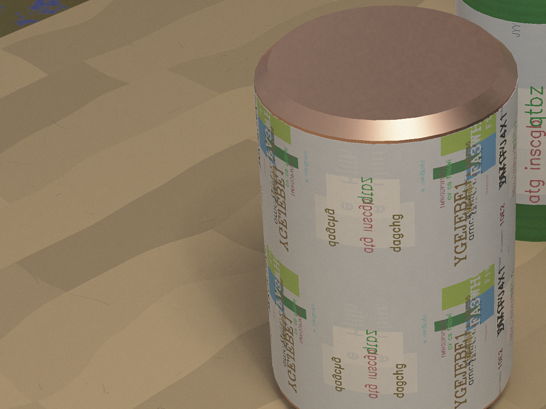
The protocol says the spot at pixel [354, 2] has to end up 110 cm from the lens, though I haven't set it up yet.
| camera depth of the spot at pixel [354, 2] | 82 cm |
